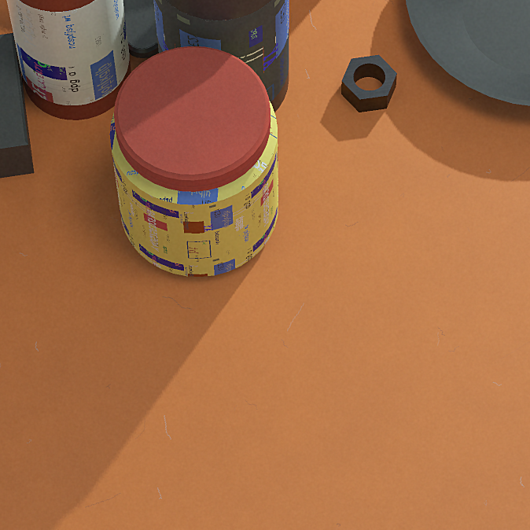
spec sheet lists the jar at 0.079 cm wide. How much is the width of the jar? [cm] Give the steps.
0.079 cm can't be right, so I'll go by the picture.
Depth: about 107.4 cm
Endpoints: (113, 163), (276, 159)
Apparent size = sqrt((276 - 113)^2 + (163 - 159)^2) = 163 px
Focal length: about 2230 px
Real size = depth * apparent size / focal length = 107.4 * 163 / 2230 = 7.9 cm
